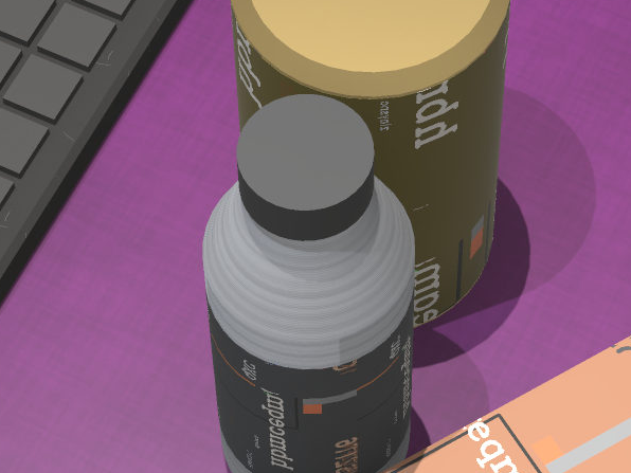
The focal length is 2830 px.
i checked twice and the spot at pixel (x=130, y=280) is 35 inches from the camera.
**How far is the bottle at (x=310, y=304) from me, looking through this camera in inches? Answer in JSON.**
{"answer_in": 29.3}

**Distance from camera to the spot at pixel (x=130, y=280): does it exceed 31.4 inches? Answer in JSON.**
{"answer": true}

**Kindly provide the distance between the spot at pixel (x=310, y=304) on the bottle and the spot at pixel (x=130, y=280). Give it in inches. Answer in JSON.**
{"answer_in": 6.2}

